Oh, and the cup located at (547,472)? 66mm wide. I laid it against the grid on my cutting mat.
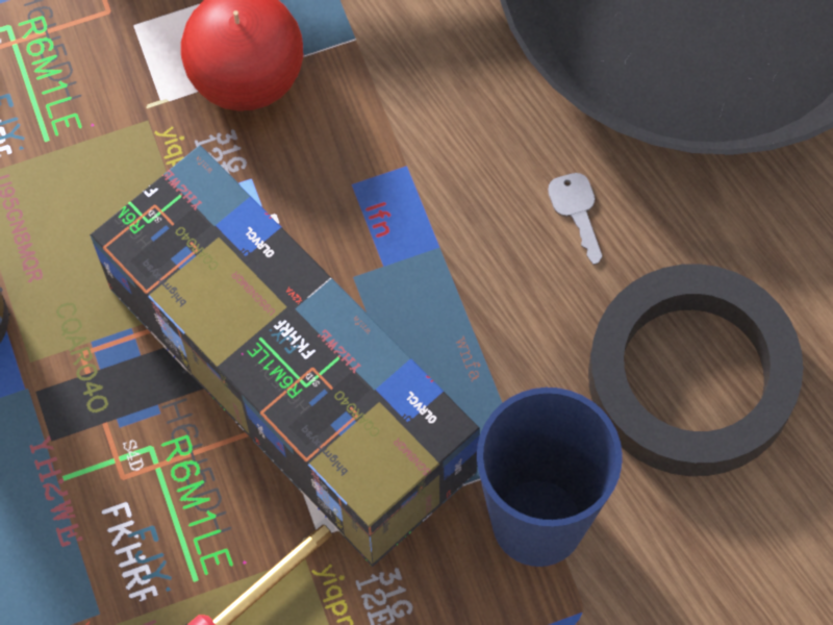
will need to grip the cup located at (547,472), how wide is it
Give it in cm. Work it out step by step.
Actual size ≈ 6.6 cm, as given
Answer: 6.6 cm
